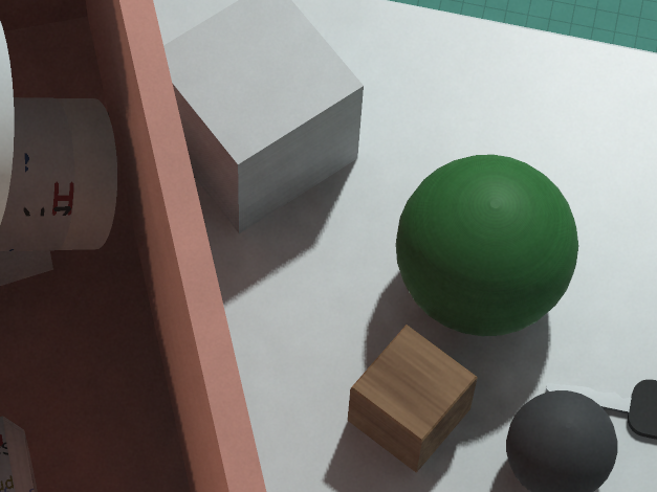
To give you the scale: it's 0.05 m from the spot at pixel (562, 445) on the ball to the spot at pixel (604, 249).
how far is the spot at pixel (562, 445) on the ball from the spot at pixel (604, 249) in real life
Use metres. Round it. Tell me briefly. 0.05 m, as you mentioned.
